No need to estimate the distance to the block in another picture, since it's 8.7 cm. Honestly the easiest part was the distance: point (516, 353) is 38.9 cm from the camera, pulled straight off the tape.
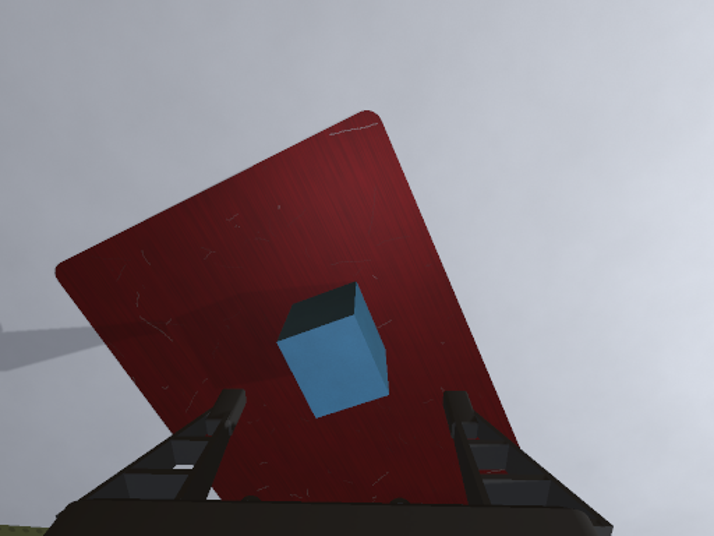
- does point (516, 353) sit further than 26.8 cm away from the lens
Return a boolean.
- true
